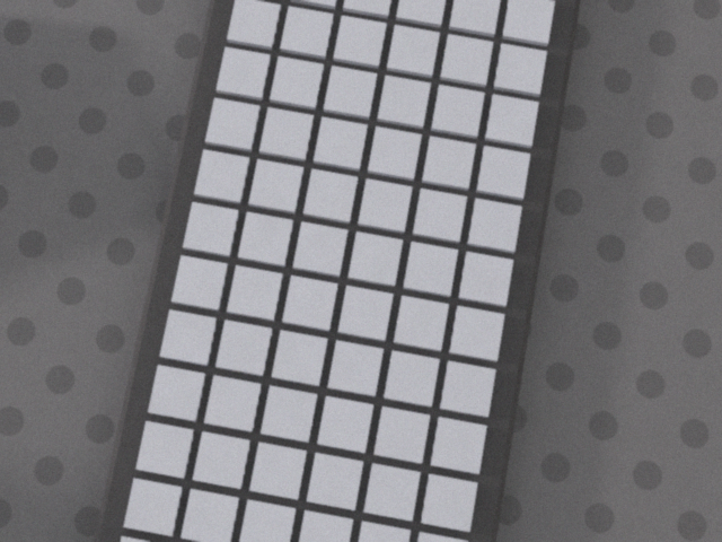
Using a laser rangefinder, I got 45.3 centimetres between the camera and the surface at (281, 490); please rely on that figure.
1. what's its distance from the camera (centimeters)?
45.3 centimetres.
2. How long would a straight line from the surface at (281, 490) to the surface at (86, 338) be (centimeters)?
8.8 centimetres.
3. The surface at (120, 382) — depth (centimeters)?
47.6 centimetres.
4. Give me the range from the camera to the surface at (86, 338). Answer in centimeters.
47.9 centimetres.
